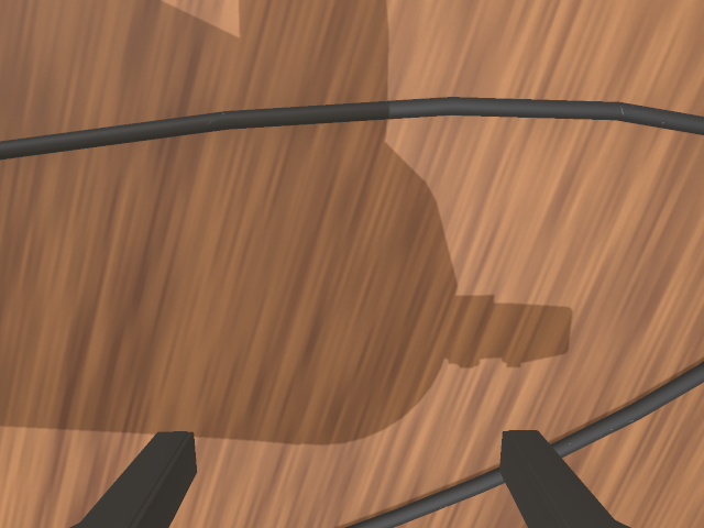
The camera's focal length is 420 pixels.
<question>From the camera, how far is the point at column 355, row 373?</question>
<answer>15 cm</answer>
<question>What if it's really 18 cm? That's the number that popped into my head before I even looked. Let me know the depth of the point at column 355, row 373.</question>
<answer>15 cm</answer>
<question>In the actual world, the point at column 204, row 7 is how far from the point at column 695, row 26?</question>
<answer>15 cm</answer>
